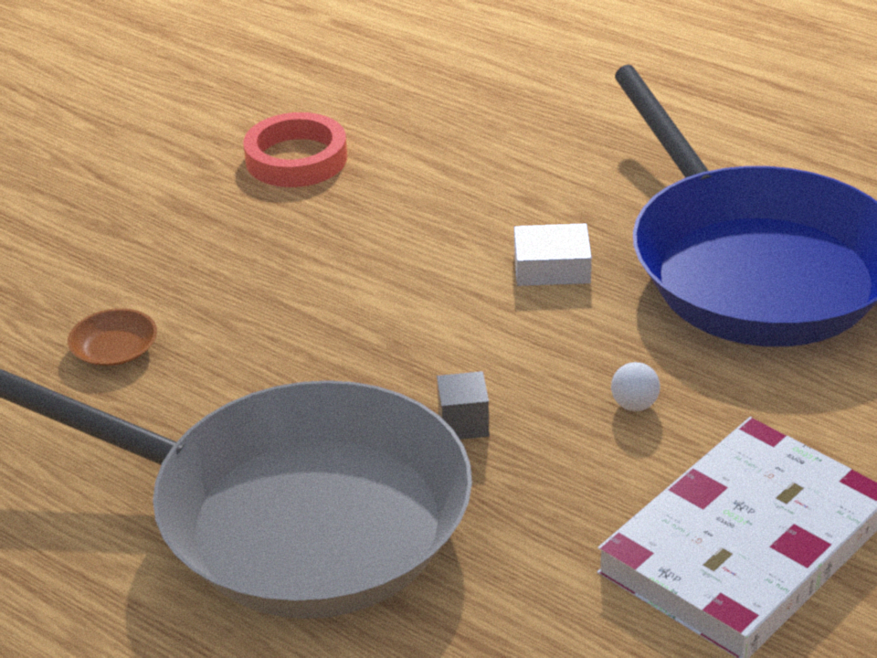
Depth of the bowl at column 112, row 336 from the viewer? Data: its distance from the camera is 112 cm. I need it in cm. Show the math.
Depth ≈ 112.0 cm (as stated)
So the depth is 112.0 cm.
